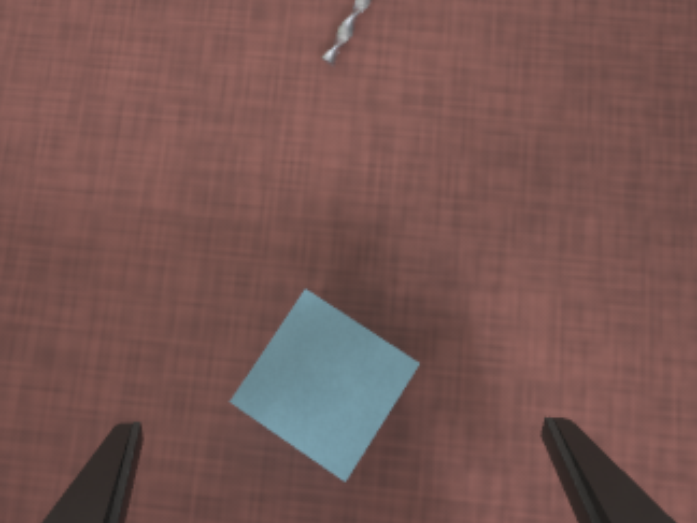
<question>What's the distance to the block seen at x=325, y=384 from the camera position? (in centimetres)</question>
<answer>Depth: 12.7 centimetres.</answer>
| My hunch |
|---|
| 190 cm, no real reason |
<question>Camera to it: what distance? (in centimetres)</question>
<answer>I'd estimate 12.7 centimetres.</answer>
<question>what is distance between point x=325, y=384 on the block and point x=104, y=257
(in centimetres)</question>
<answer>Approximately 6.3 centimetres.</answer>
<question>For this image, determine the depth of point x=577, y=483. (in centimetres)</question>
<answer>It's roughly 11.6 centimetres from the lens.</answer>
